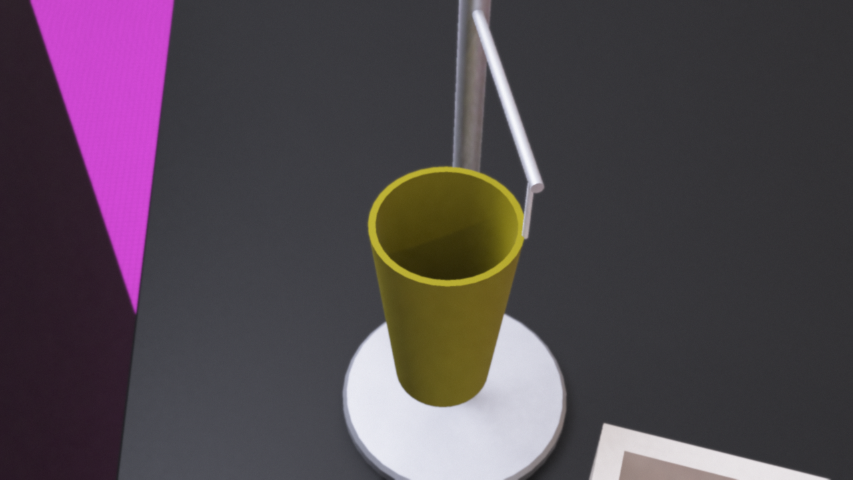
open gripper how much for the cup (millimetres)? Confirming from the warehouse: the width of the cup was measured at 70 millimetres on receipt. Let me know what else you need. 70
